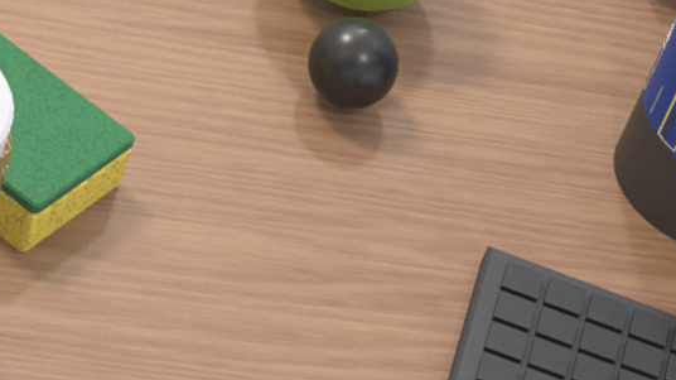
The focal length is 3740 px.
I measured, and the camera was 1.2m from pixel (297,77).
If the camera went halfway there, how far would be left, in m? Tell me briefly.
That would be 0.6m.
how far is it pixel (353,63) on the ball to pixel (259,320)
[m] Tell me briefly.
Straight line: 0.1m.
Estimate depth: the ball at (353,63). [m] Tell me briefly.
The camera is 1.2m from the ball at (353,63).
